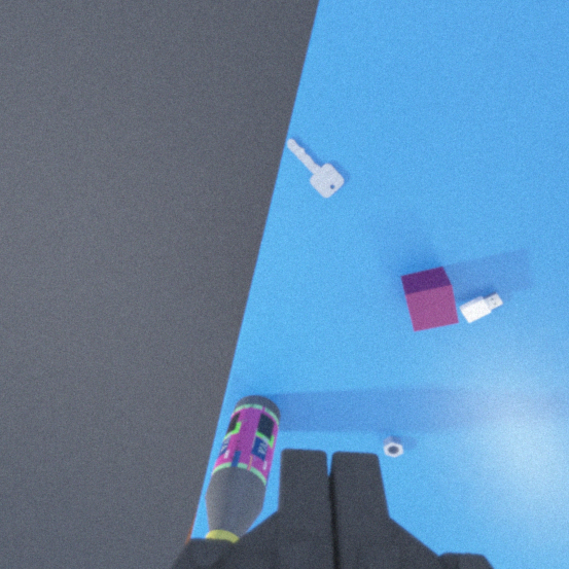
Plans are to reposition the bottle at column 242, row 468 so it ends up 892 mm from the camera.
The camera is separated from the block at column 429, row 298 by 350 mm.
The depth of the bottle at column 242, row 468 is 383 mm.
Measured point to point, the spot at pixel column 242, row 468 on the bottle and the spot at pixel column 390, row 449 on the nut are 181 mm apart.
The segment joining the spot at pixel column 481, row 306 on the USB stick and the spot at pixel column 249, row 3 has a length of 753 mm.
